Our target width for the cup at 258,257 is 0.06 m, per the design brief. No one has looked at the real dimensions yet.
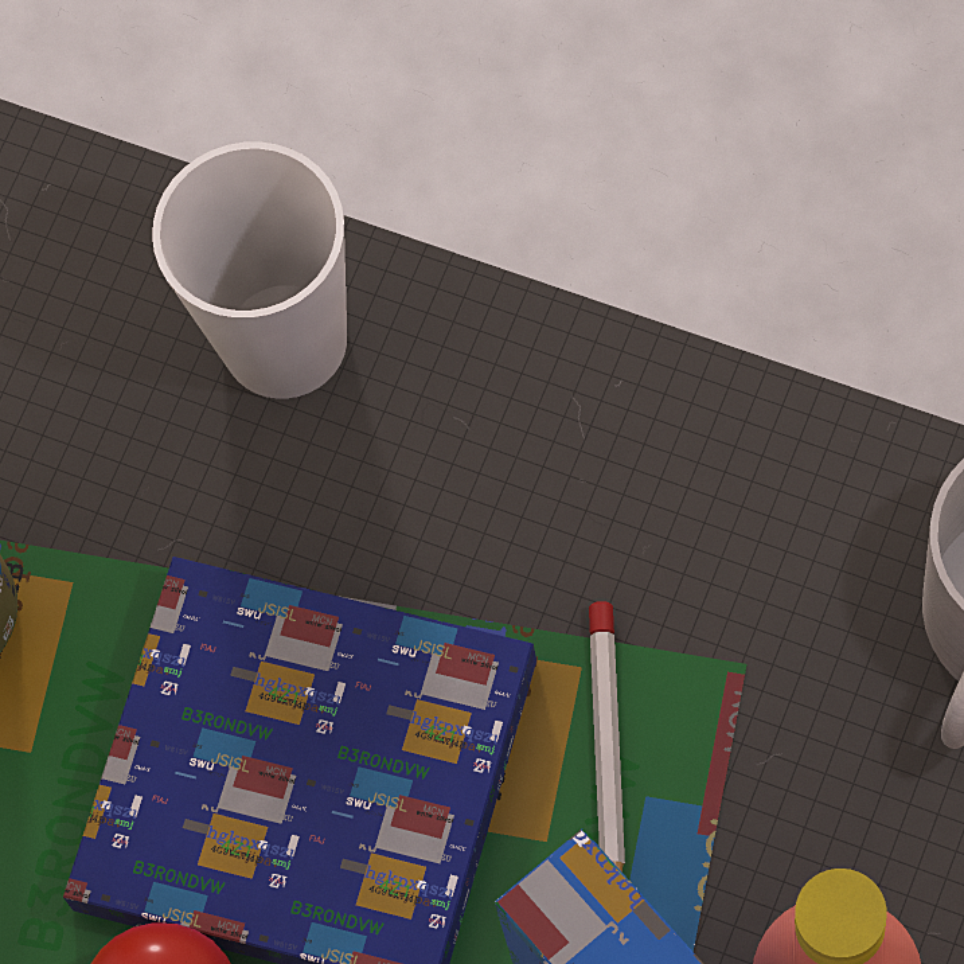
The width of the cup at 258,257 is 0.07 m.
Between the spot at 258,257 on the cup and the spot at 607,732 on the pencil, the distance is 0.25 m.
